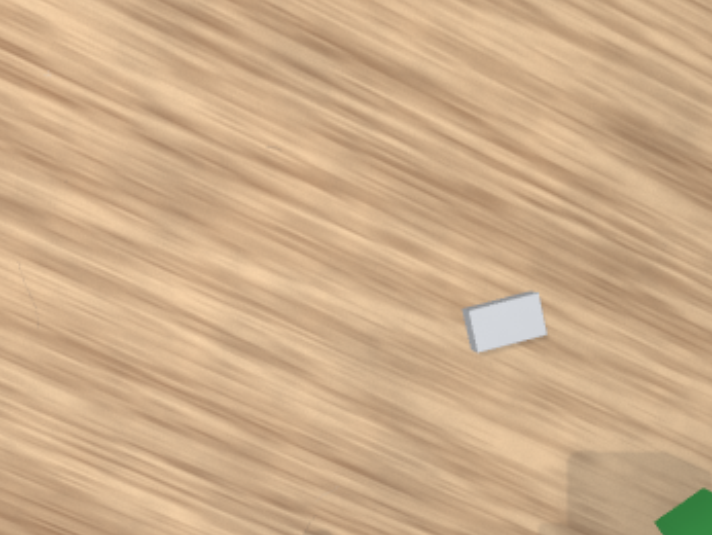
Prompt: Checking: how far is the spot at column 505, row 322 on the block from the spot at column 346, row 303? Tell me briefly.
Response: Somewhere around 71 millimeters.

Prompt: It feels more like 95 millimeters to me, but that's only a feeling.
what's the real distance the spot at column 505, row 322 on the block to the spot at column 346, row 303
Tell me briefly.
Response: roughly 71 millimeters

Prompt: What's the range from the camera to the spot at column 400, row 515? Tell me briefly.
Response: Estimated at 264 millimeters.

